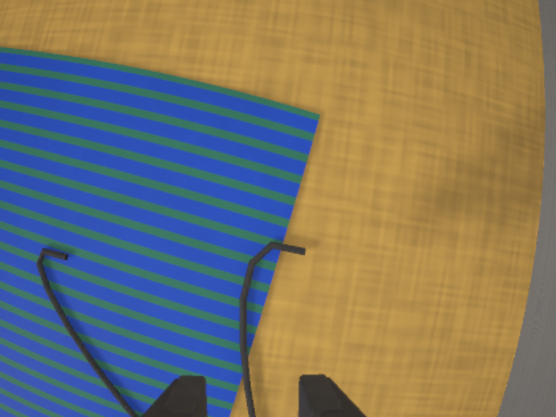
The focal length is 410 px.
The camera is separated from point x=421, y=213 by 217 mm.
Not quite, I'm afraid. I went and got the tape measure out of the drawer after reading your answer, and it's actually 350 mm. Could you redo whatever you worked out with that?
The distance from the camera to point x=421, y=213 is 350 mm.
